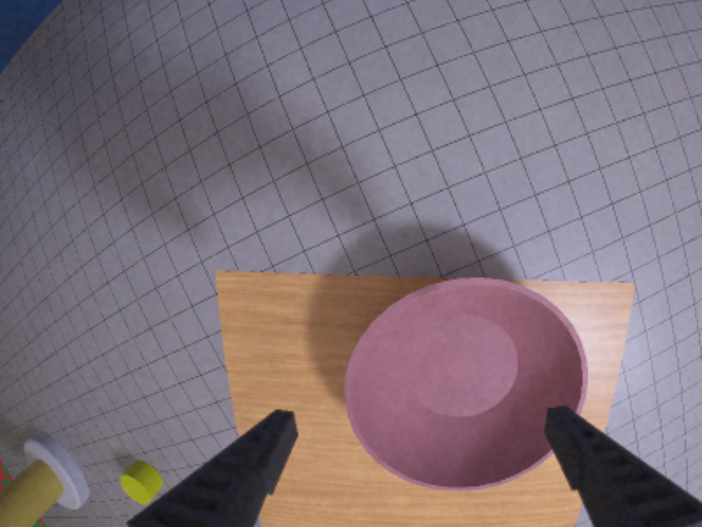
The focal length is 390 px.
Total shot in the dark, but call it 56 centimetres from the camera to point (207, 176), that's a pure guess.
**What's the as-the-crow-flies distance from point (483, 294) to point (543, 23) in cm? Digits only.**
15.6

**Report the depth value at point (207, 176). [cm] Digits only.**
21.9

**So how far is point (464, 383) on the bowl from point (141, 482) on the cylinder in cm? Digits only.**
26.7

